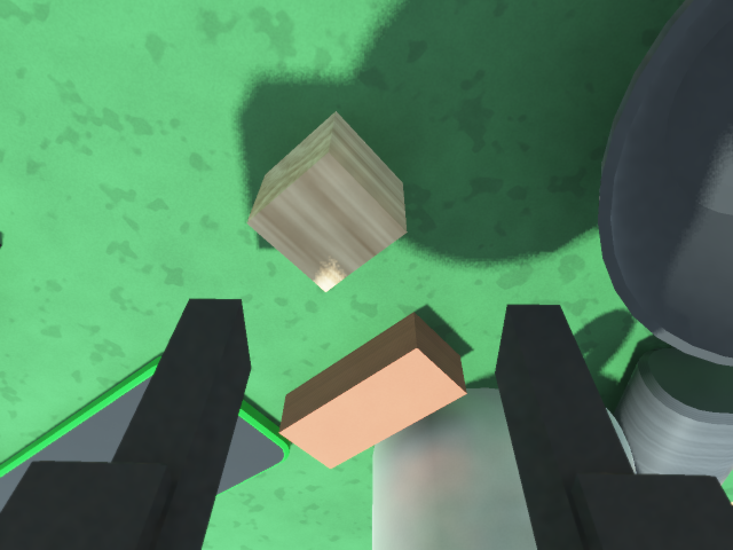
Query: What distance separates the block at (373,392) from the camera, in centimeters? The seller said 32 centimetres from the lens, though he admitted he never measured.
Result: 20.2 centimetres.
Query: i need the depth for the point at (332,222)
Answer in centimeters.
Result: Estimated at 15 centimetres.
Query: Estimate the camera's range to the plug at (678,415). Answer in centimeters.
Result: Roughly 18.7 centimetres from the viewpoint.
